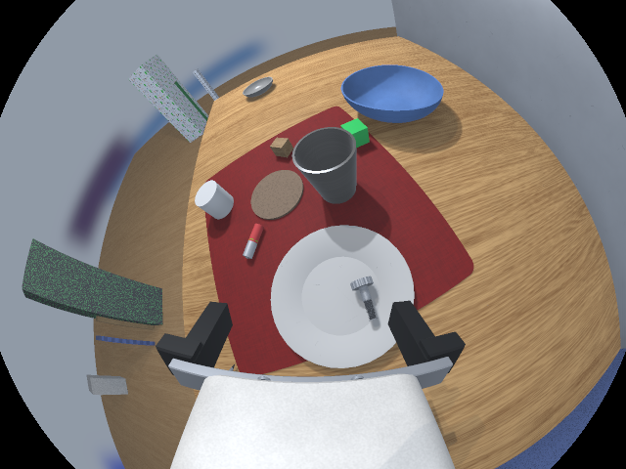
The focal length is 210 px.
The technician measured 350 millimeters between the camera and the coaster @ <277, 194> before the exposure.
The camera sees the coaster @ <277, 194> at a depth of 350 millimeters.
